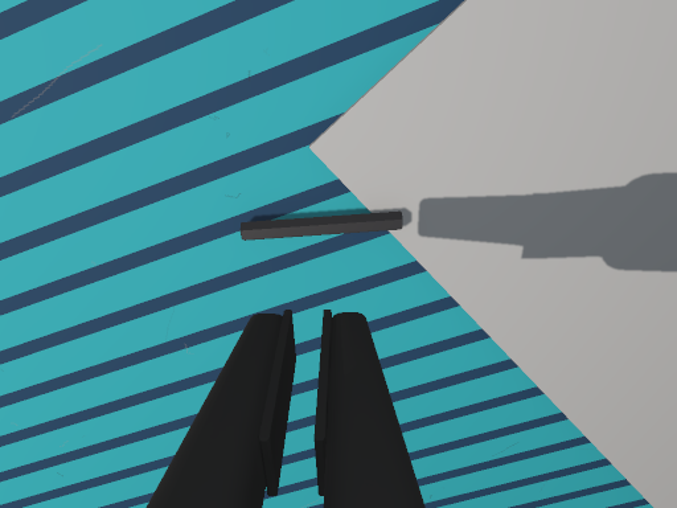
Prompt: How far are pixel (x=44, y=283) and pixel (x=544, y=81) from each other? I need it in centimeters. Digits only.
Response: 20

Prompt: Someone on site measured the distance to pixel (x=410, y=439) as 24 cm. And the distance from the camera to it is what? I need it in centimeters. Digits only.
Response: 24

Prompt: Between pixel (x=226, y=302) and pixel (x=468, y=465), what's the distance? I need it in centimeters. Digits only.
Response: 15.8

